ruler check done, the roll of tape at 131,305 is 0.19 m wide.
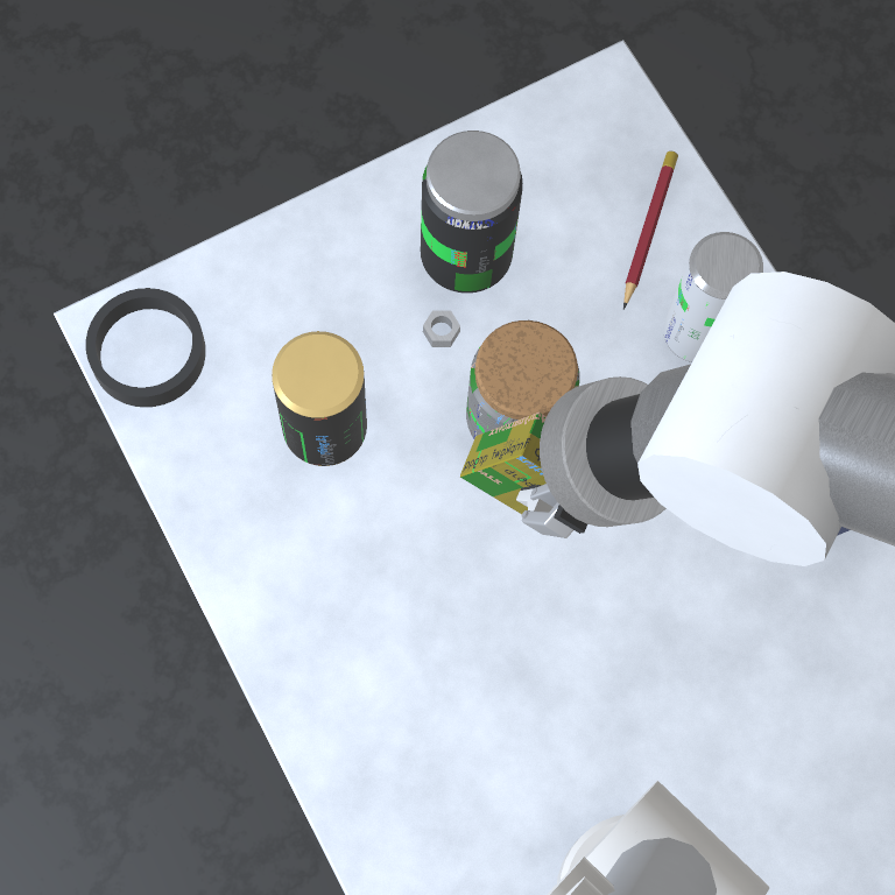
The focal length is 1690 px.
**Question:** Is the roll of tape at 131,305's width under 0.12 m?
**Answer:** no

